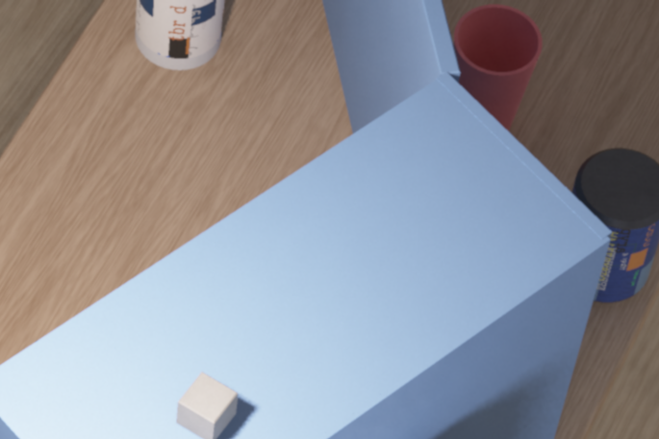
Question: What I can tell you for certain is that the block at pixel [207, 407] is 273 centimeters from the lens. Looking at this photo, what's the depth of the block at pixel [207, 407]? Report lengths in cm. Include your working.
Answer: Distance from the camera = 273.0 cm, as given
Answer: 273.0 cm
